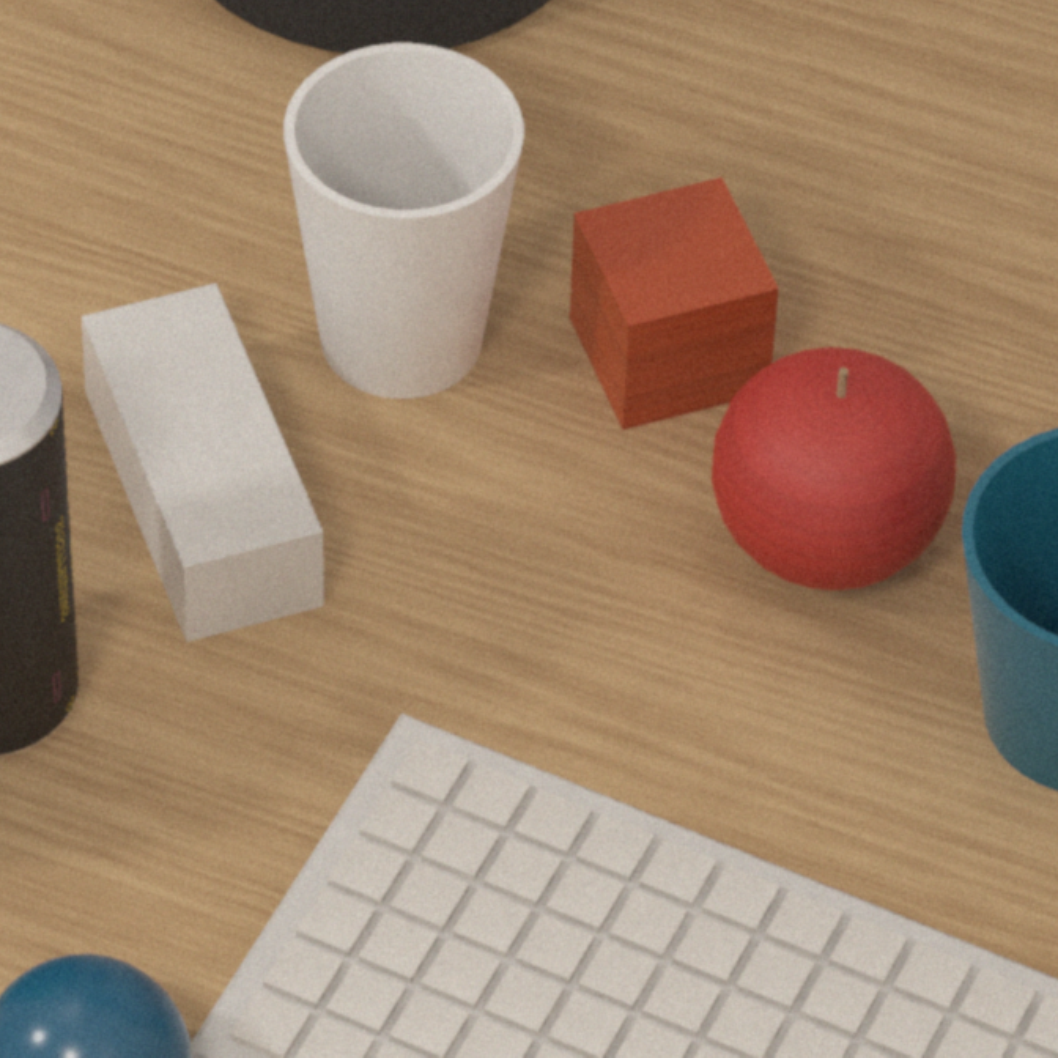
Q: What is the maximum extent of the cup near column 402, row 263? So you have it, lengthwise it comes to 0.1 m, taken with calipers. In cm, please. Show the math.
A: Real size = 10.0 cm (as stated)
Answer: 10.0 cm
